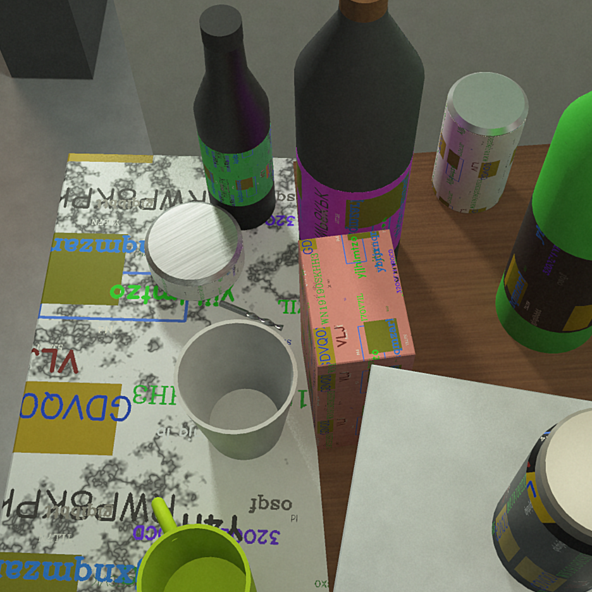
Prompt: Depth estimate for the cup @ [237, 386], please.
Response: 30.2 inches

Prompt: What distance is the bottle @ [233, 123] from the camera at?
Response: 28.3 inches

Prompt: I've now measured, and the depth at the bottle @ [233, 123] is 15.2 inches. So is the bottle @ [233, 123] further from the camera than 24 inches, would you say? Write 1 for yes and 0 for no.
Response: 0

